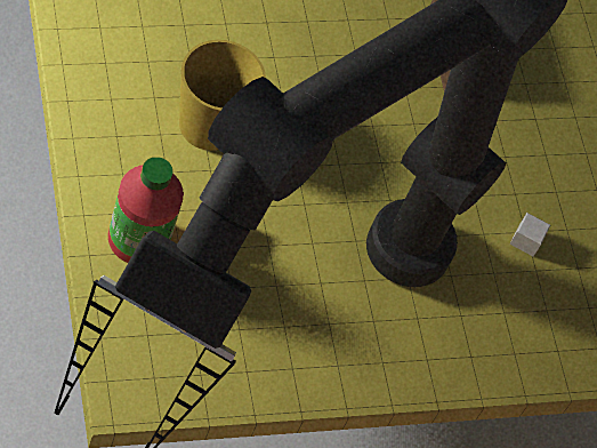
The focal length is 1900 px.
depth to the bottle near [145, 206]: 1.85 metres
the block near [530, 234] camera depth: 2.02 metres
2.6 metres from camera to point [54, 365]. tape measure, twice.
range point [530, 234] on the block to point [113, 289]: 0.62 metres
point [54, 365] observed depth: 2.6 metres
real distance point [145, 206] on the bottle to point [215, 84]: 0.23 metres
